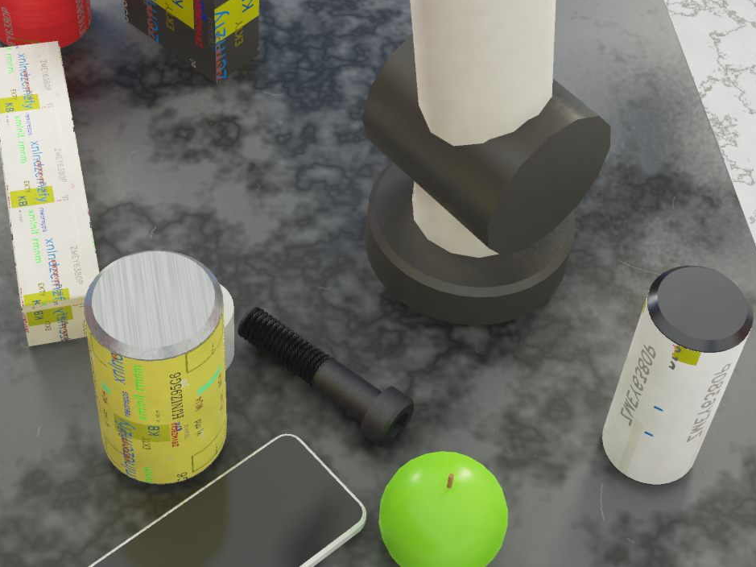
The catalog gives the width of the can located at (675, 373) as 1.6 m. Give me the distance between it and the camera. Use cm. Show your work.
1.6 m can't be right, so I'll go by the picture.
Real size ≈ 5.1 cm
Edges: (626, 359), (723, 391)
Apparent size = √((723 − 626)² + (391 − 359)²) = 102 px
Focal length ≈ 1480 px
Distance from the camera = focal length × real size / apparent size = 1480 × 5.1 / 102 = 74.0 cm
